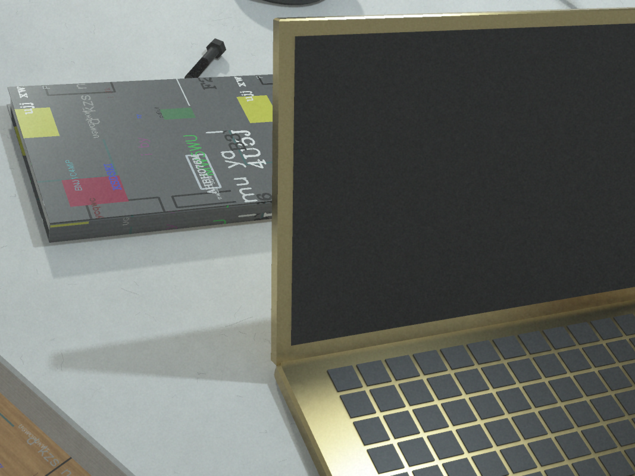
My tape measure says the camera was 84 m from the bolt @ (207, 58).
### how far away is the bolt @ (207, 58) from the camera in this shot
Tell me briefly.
It looks closer to 84.2 cm, so I'd double-check that 84 m.

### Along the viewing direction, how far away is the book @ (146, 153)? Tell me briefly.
Roughly 73.4 cm from the viewpoint.

